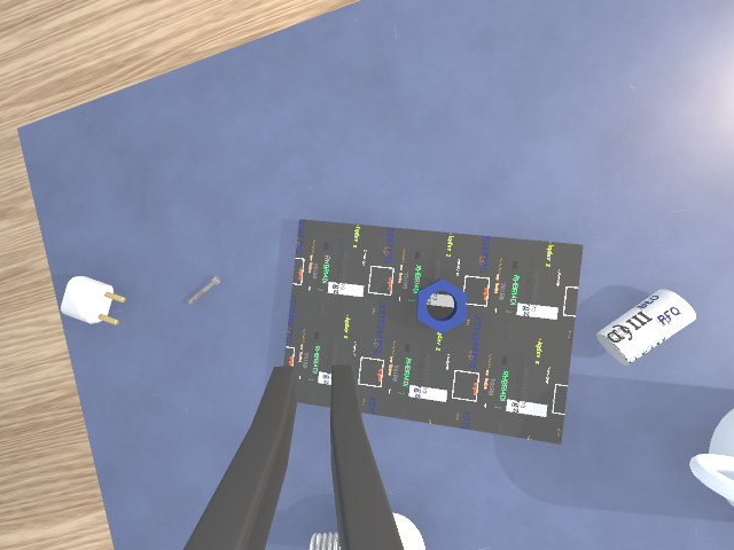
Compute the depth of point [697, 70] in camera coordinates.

274 mm

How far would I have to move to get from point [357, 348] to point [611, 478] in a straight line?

198 mm

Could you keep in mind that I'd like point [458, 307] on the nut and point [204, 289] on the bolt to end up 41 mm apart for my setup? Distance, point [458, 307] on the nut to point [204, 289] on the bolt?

195 mm

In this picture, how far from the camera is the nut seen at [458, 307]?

261 mm

